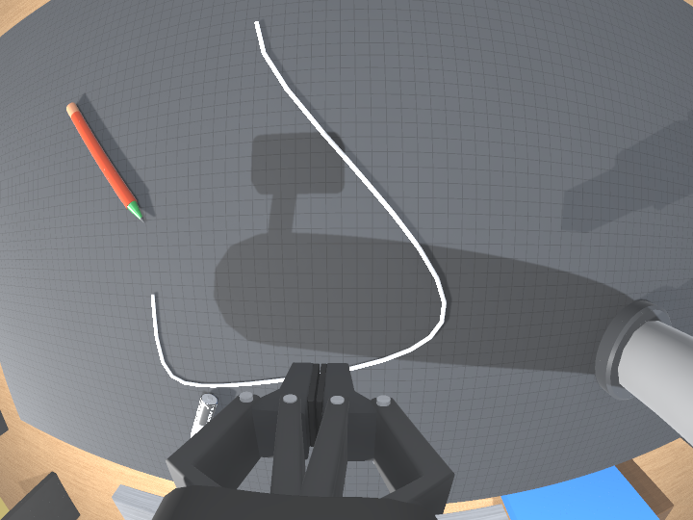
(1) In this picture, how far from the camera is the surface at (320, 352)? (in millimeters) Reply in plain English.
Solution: The z-distance from the camera to the surface at (320, 352) is 231 mm.
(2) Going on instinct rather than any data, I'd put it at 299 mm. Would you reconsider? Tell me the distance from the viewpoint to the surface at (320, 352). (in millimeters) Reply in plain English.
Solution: Measured from the camera, the surface at (320, 352) is 231 mm away.
